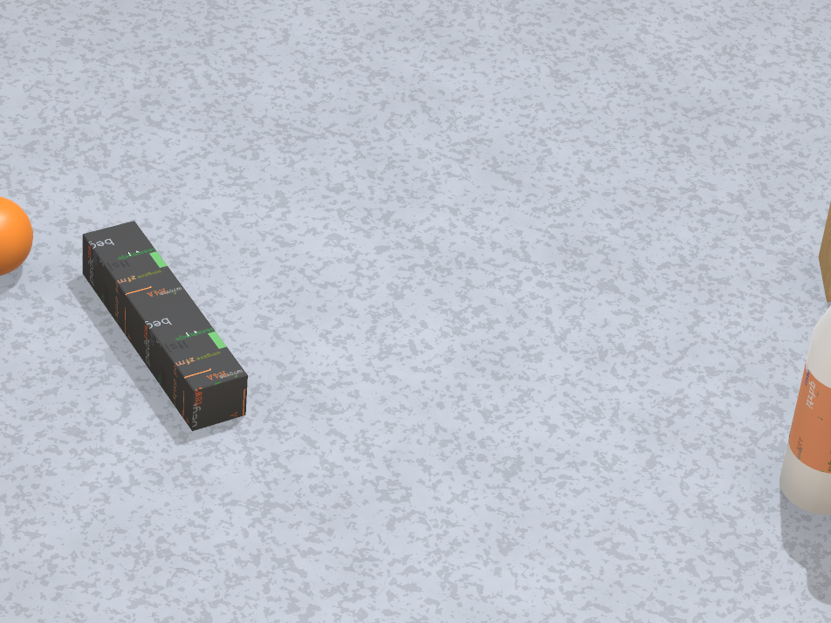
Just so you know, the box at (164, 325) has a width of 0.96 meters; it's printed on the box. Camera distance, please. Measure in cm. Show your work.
0.96 meters can't be right, so I'll go by the picture.
True size ≈ 5.4 cm
Endpoints: (133, 345), (194, 304)
Apparent size = sqrt((194 - 133)^2 + (345 - 304)^2) = 73 px
Focal length ≈ 2620 px
Distance = focal length * true size / apparent size = 2620 * 5.4 / 73 = 193.8 cm
